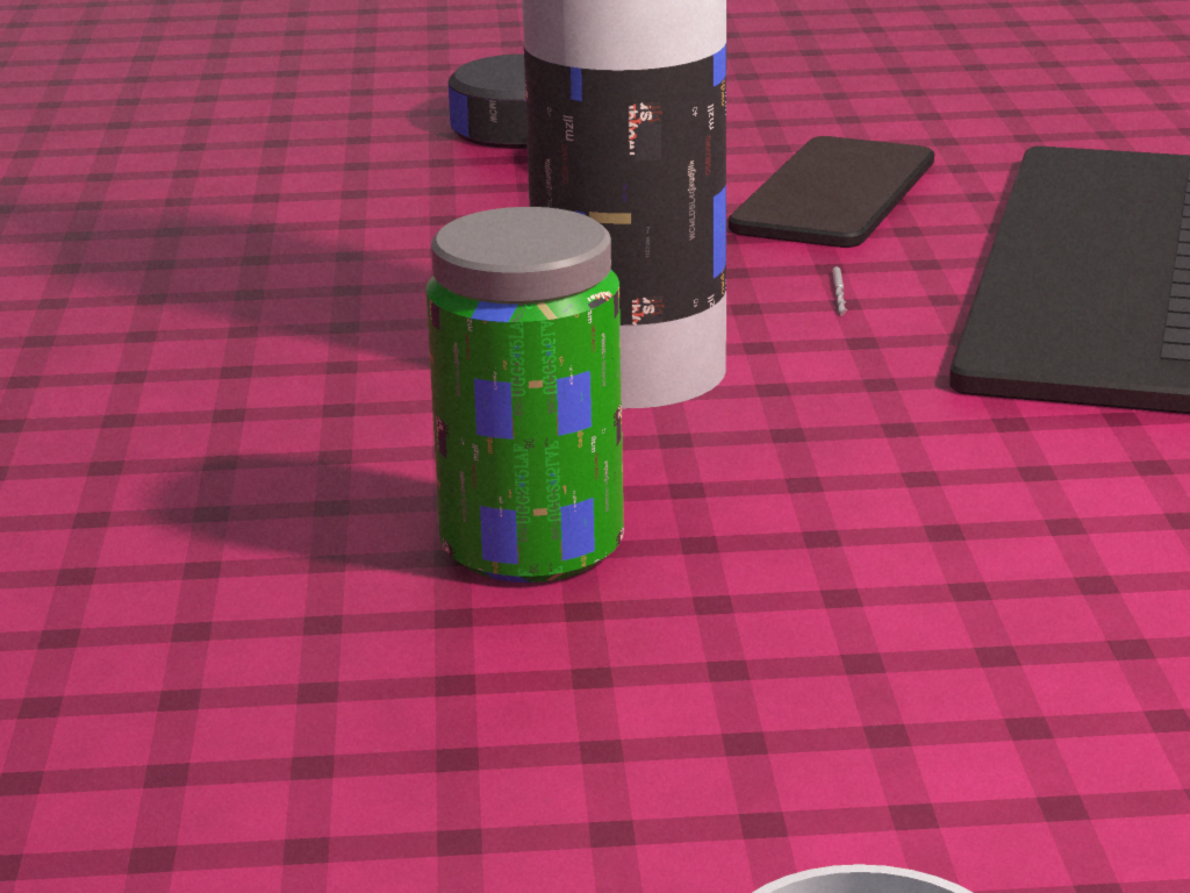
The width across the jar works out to 7.1 centimetres.
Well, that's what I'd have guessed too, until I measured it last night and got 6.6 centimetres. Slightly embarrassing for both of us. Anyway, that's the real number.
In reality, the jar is 6.6 centimetres wide.
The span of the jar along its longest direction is 13.3 centimetres.
